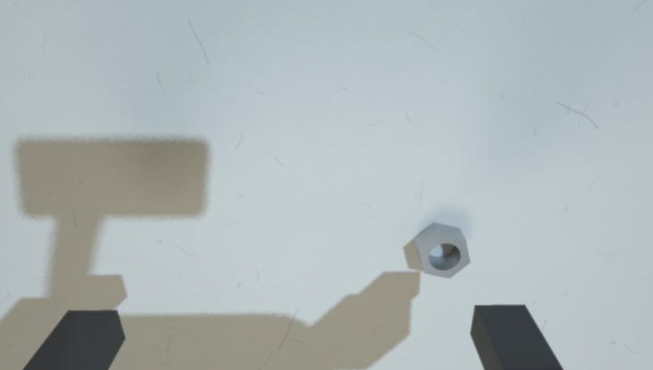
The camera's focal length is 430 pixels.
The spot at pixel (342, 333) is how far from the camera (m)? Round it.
0.17 m
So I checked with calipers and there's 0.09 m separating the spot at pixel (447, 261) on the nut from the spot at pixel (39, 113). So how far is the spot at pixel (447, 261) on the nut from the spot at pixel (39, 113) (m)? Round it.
0.09 m
